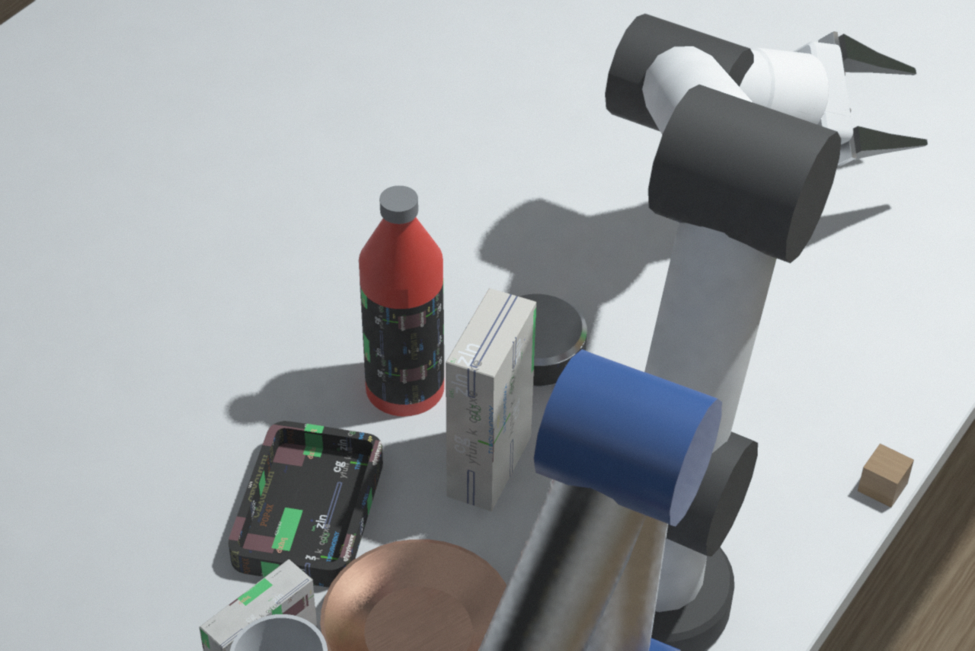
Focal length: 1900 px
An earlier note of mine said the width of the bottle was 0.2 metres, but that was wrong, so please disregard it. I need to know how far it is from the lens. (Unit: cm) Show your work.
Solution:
Physical span ≈ 6.7 cm
Edges: (360, 301), (443, 300)
Span in pixels = sqrt((443 - 360)^2 + (301 - 300)^2) = 83 px
Depth = focal length * physical span / span in pixels = 1900 * 6.7 / 83 = 153.4 cm
